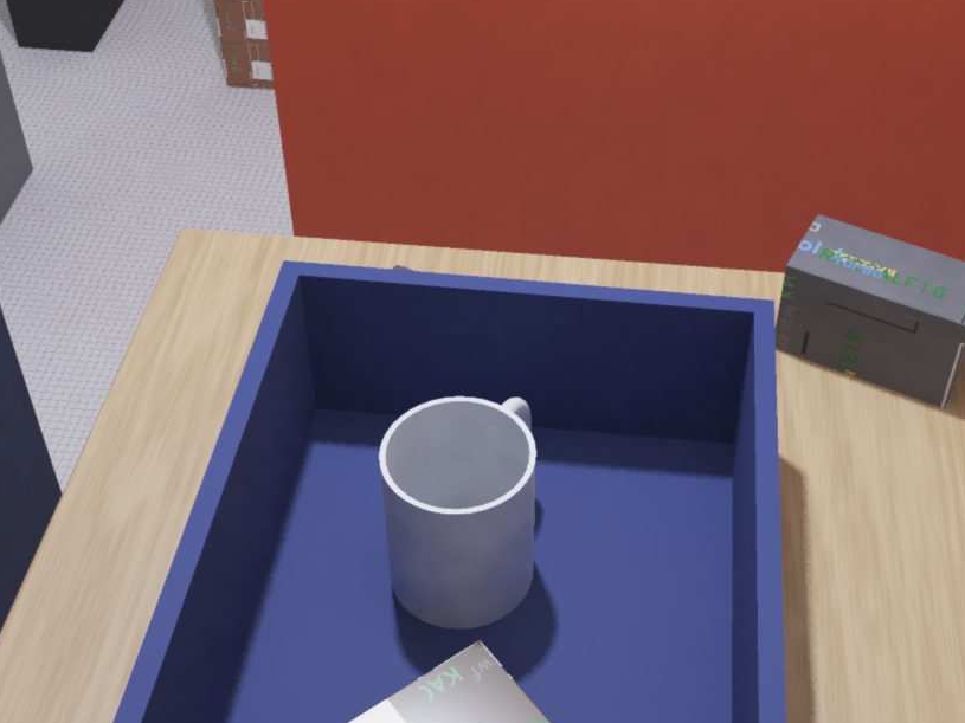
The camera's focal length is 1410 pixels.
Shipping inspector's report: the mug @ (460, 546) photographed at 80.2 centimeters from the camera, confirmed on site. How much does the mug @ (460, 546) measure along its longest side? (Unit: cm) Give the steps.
Distance from the camera = 80.2 cm (from the question)
Edge pixels: (458, 398), (458, 627)
Span in the image = 627 - 398 = 229 px
Real span = distance from the camera · span in the image / focal length = 80.2 · 229 / 1410 = 13.0 cm
